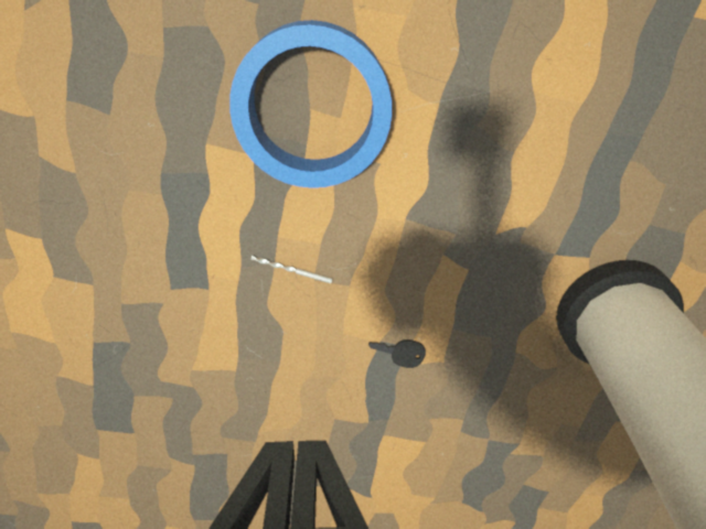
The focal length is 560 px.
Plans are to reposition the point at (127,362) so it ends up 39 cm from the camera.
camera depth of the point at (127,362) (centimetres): 46
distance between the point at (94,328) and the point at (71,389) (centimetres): 7
